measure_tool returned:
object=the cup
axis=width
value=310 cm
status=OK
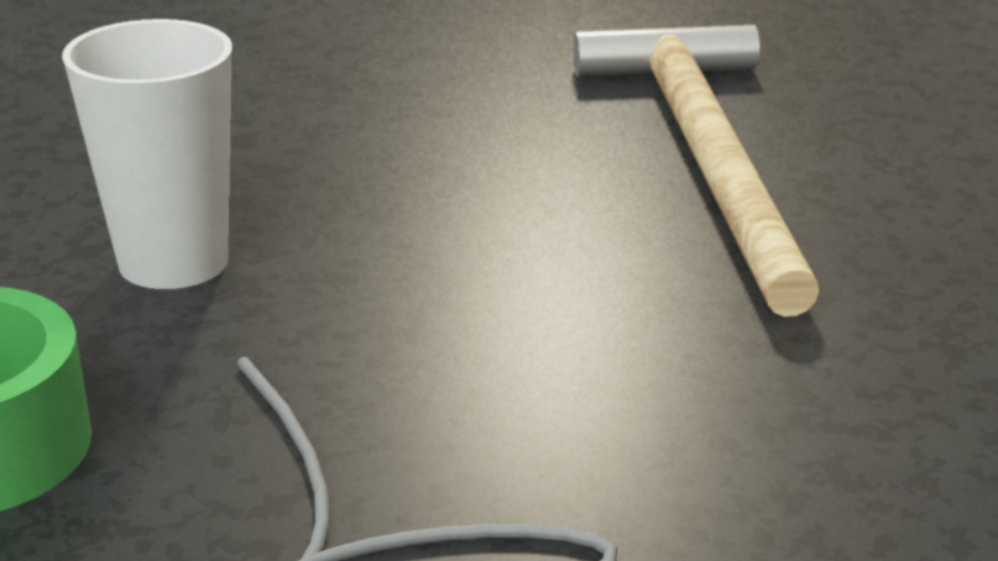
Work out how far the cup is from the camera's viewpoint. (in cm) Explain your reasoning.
310 cm can't be right, so I'll go by the picture.
True size ~ 6.2 cm
Edges: (89, 154), (229, 154)
Apparent size = 229 - 89 = 140 px
Focal length ~ 1700 px
Depth = focal length * true size / apparent size = 1700 * 6.2 / 140 = 75.3 cm
